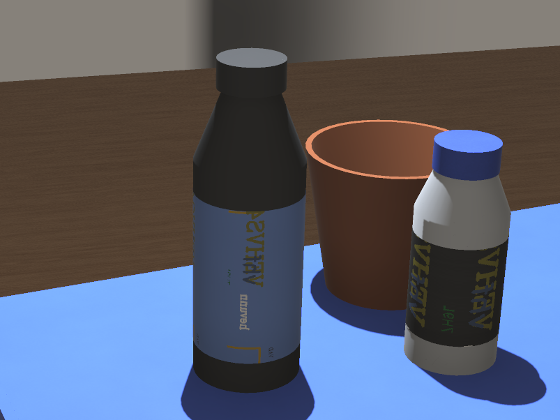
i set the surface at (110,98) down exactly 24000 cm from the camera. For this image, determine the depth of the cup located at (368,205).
It's roughly 60.6 cm from the lens.
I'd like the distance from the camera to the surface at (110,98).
Roughly 518.8 cm. The 24000 cm figure must have the wrong number or unit.
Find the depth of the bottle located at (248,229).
Its depth is about 52.8 cm.
